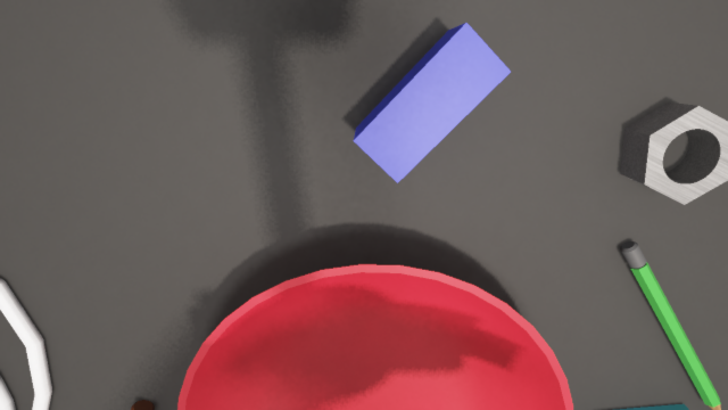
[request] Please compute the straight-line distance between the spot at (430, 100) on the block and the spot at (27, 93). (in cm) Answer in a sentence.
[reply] A straight line from the spot at (430, 100) on the block to the spot at (27, 93) would be 15.8 cm long.
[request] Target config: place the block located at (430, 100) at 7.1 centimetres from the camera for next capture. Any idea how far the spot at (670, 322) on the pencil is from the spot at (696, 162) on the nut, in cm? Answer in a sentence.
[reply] The direct distance between the spot at (670, 322) on the pencil and the spot at (696, 162) on the nut works out to 7.3 cm.
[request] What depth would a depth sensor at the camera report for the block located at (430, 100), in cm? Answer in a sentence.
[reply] Seen from the camera, the block located at (430, 100) lies at a depth of 14.3 cm.
